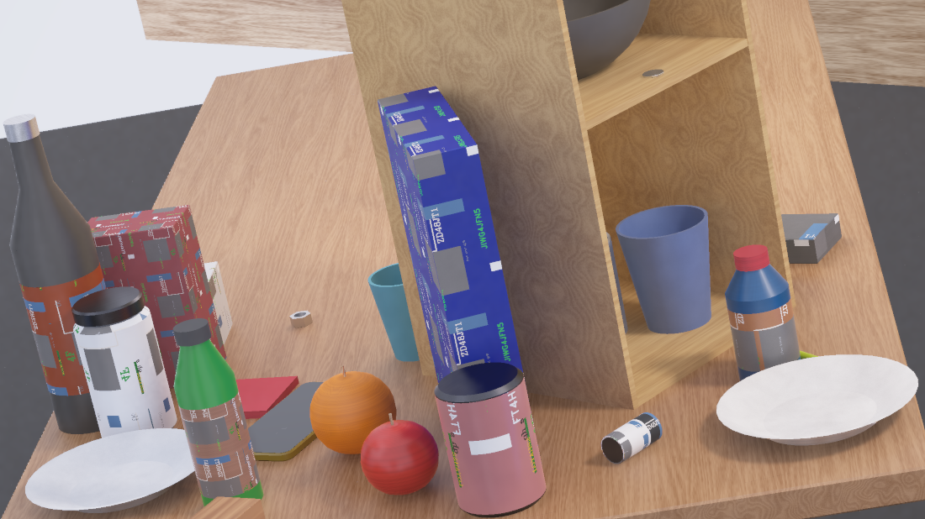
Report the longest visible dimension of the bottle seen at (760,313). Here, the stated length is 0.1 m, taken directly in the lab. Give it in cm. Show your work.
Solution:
Actual size ≈ 10.0 cm (as stated)
So the length is 10.0 cm.
